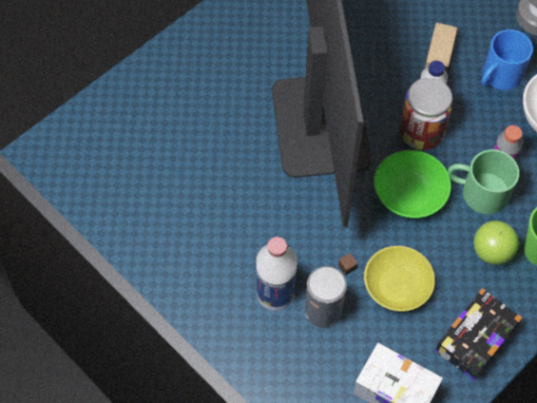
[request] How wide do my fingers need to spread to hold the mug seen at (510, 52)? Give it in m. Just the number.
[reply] 0.08
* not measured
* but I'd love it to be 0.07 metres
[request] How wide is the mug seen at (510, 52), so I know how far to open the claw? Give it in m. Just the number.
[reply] 0.08
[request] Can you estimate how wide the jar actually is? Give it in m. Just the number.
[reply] 0.08
